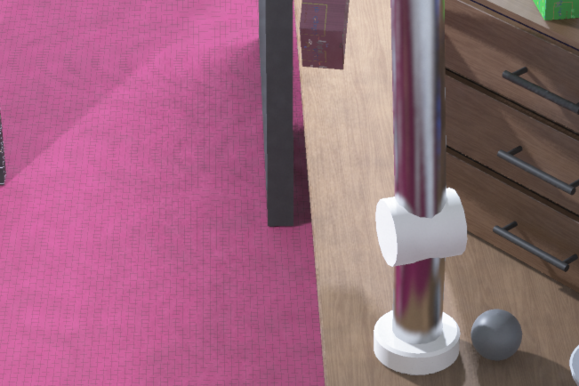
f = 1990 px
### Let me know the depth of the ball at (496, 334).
About 256 centimeters.

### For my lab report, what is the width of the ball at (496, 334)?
About 6 centimeters.

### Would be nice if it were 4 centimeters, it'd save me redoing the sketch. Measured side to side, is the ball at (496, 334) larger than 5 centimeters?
Yes.

